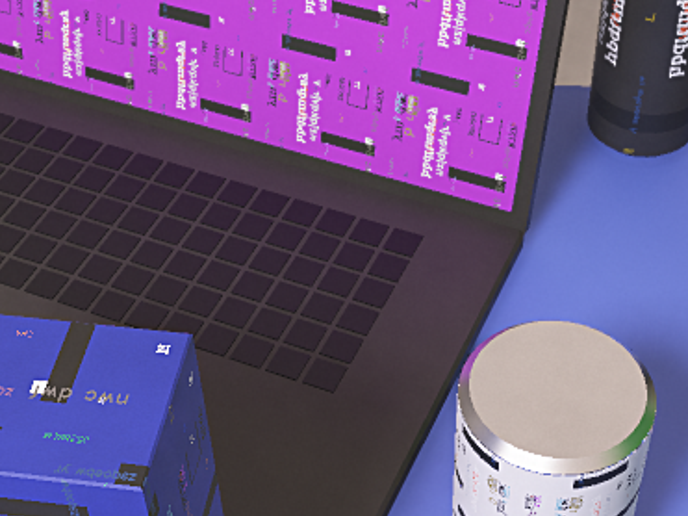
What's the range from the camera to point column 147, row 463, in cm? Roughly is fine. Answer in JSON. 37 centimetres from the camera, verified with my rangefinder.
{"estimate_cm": 37}
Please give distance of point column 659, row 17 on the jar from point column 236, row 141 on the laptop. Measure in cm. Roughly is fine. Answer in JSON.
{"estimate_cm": 23}
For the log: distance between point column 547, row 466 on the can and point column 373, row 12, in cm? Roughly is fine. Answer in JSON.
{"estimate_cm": 28}
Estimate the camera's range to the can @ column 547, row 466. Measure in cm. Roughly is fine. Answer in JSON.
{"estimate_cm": 47}
